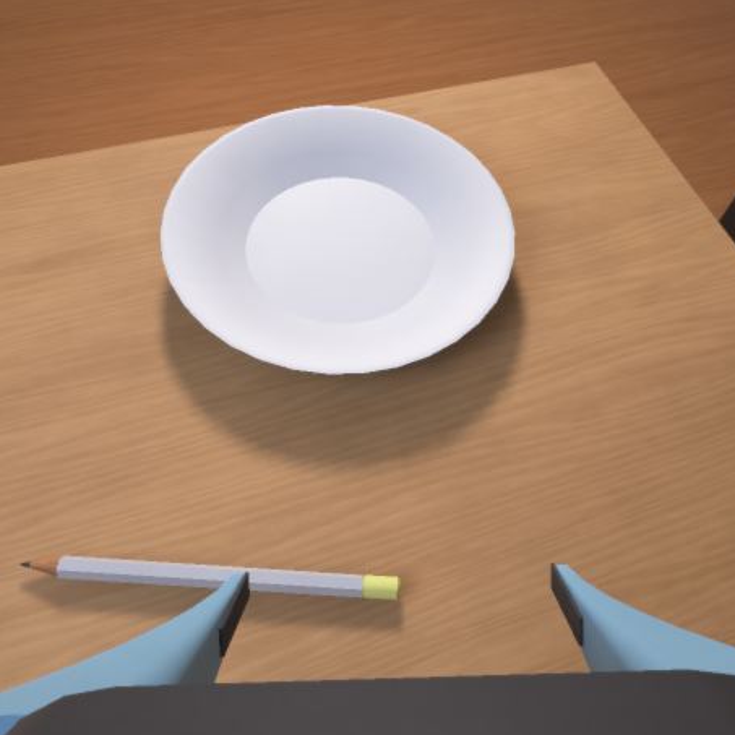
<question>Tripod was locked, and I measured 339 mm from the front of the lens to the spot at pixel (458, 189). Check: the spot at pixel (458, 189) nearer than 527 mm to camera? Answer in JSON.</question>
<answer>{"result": true}</answer>
